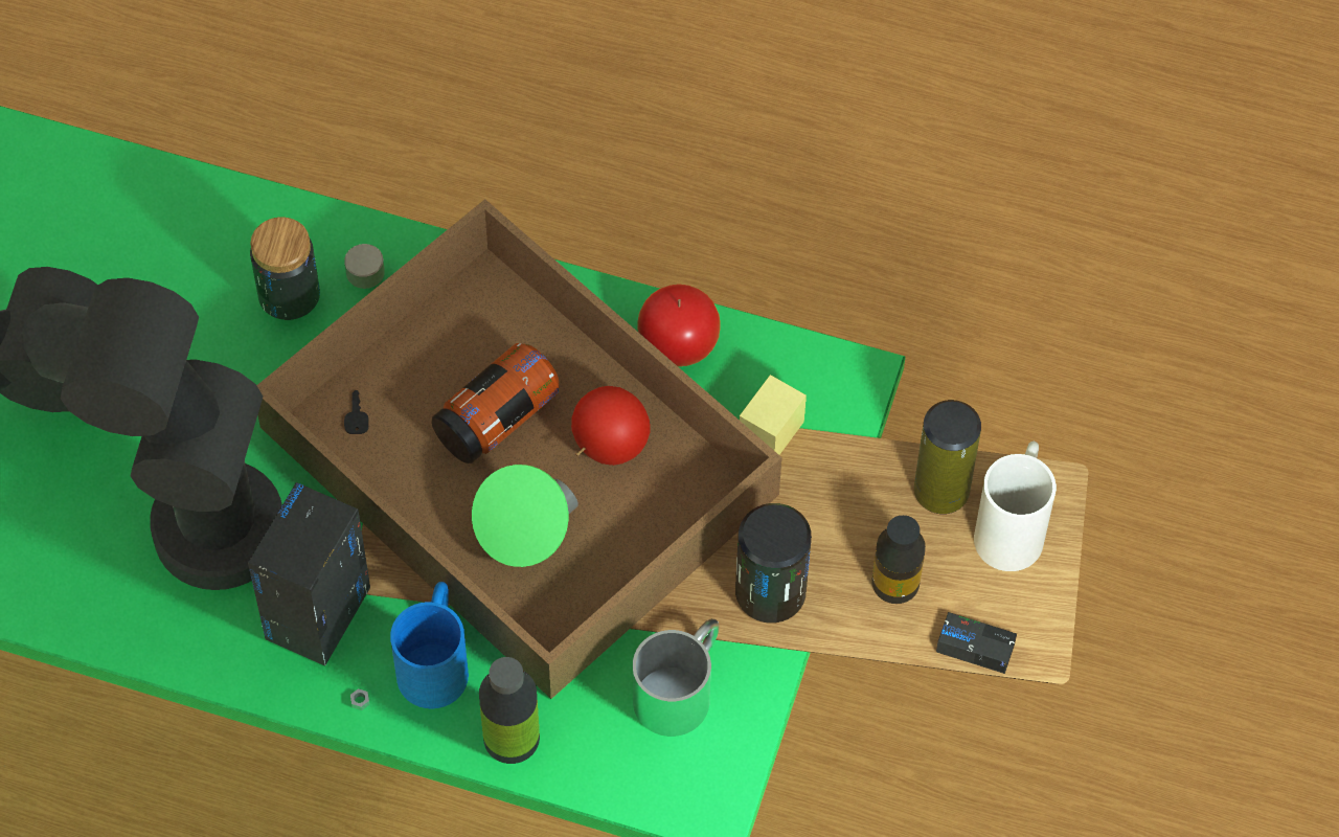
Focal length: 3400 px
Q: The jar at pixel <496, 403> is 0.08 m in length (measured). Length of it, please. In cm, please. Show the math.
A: Real span = 8.0 cm (from the question)
There's nothing to calculate: the length is 8.0 cm.
